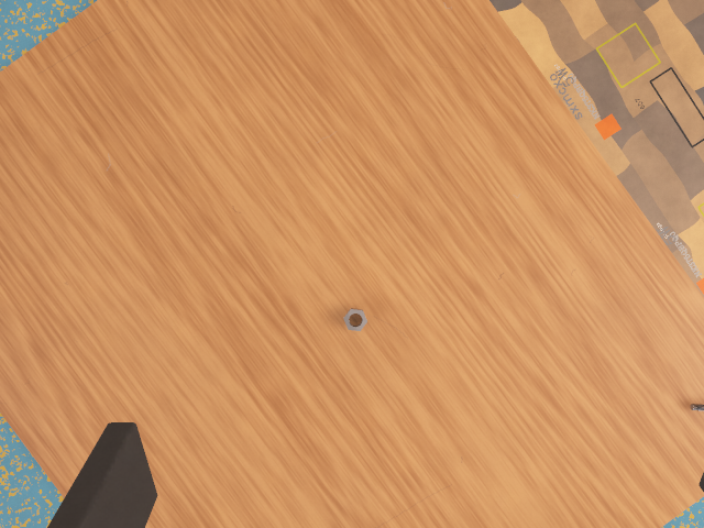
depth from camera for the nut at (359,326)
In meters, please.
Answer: 0.315
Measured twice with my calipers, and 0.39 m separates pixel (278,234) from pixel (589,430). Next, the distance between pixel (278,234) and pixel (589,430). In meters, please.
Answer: 0.39
